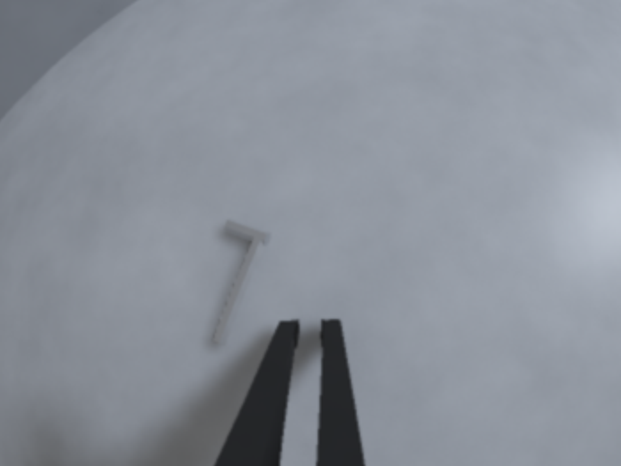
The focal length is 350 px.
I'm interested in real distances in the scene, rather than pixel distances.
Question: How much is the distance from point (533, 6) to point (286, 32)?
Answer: Roughly 177 mm in a straight line.

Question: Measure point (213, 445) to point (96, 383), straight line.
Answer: Around 76 mm.

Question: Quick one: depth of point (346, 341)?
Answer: That's 141 mm.

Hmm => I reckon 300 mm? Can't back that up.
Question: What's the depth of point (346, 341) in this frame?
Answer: I'd say 141 mm.

